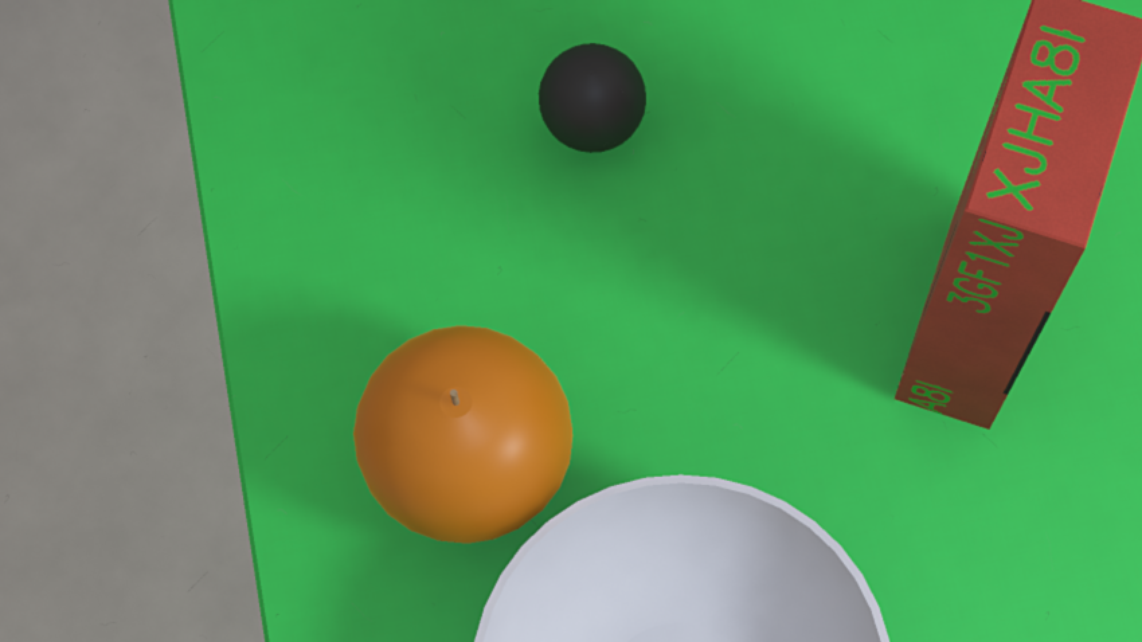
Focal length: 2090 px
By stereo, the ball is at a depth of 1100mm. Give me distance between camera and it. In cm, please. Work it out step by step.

Depth = 110.0 cm (as stated)
So the depth is 110.0 cm.
